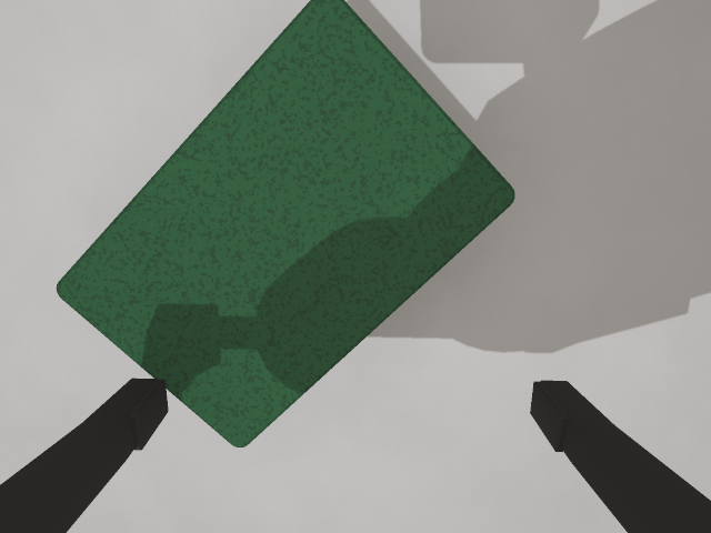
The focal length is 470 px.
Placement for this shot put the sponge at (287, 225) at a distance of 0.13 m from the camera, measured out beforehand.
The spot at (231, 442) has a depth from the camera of 0.146 m.
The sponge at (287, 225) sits 0.13 m from the camera.
